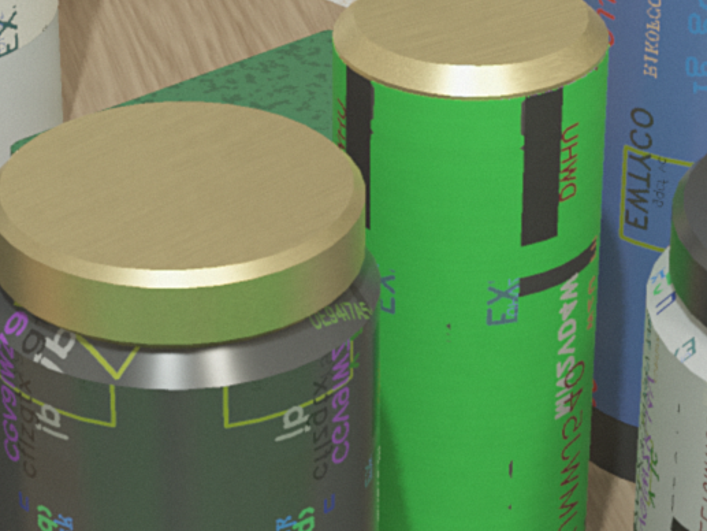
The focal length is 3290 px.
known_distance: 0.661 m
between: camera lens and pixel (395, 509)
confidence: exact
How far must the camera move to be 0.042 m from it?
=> 0.619 m.
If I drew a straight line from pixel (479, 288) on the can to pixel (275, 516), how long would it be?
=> Around 0.083 m.
